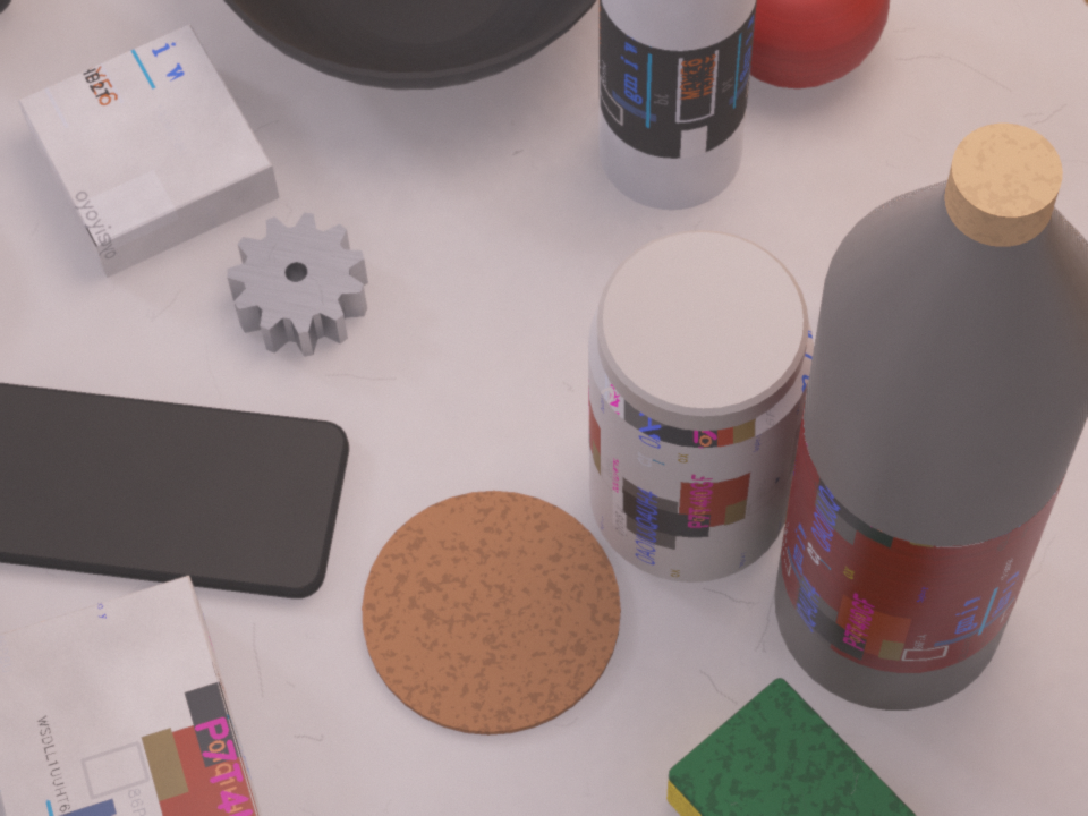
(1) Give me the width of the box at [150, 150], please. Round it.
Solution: about 0.08 m
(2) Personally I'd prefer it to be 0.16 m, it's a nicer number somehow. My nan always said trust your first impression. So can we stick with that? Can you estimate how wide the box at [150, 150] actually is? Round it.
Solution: about 0.08 m
